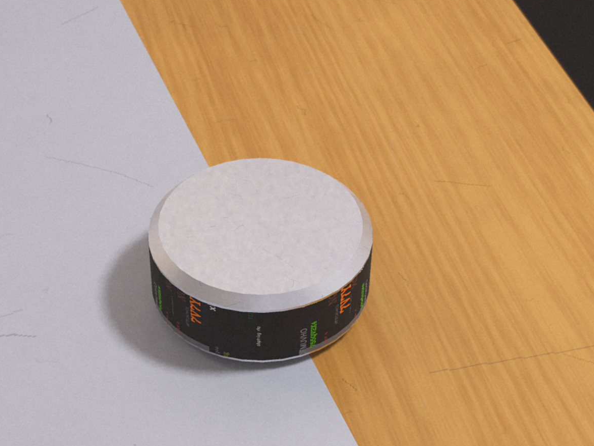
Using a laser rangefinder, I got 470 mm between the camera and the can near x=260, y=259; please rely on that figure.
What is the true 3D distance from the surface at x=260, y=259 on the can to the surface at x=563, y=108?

201 mm

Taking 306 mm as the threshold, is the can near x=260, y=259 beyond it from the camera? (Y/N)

Y

